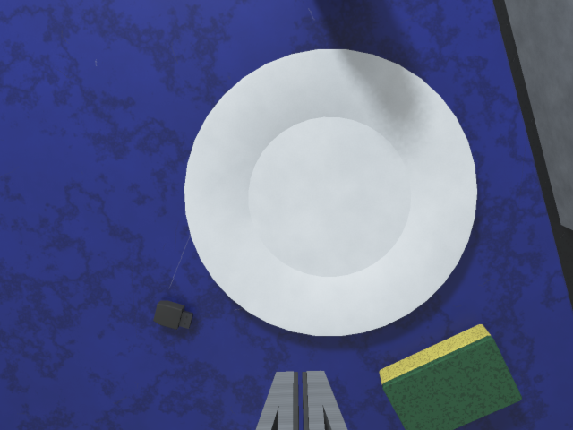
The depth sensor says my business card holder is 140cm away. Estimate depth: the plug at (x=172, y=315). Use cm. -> 39.6
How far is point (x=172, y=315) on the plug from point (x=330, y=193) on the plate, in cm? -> 16.8
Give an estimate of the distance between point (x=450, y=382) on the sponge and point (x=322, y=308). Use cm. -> 12
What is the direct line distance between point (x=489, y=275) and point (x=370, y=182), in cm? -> 12.8
